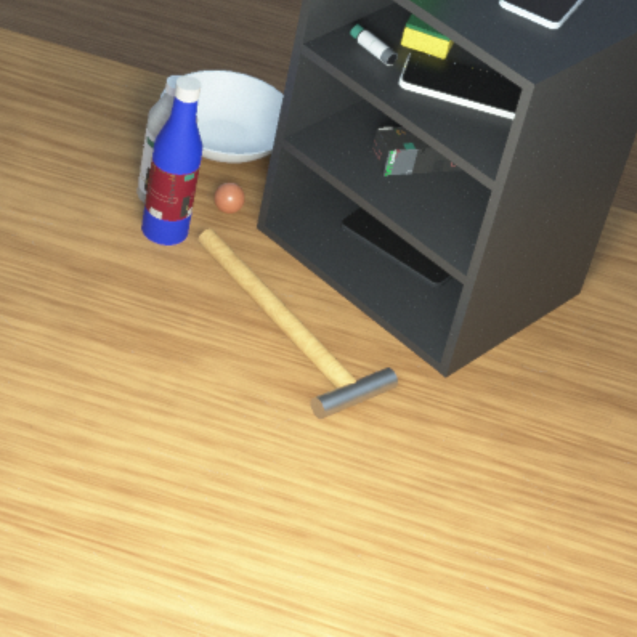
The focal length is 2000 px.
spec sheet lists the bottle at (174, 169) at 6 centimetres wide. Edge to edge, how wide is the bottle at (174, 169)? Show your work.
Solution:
Physical span = 6.0 cm (from the question)
So the width is 6.0 cm.
